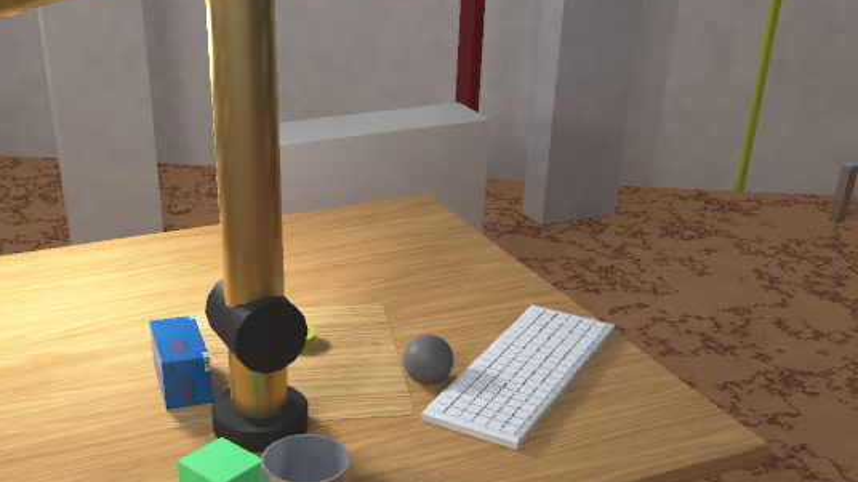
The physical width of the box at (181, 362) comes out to 0.07 metres.
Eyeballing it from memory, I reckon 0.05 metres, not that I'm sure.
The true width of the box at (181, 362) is 0.07 metres.
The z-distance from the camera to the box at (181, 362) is 1.29 metres.
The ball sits 1.33 metres from the camera.
